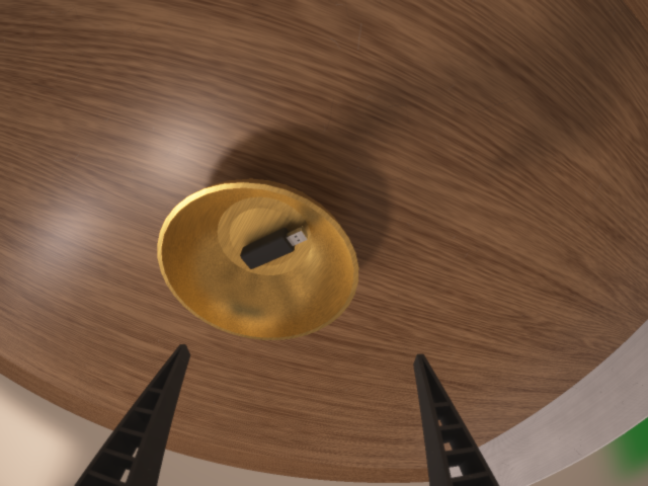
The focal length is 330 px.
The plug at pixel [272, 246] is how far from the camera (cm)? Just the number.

21.7

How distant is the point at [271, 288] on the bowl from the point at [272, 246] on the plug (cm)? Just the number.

4.6

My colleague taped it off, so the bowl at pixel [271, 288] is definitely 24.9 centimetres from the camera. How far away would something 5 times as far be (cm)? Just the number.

124.5

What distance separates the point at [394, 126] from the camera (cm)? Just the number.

18.5

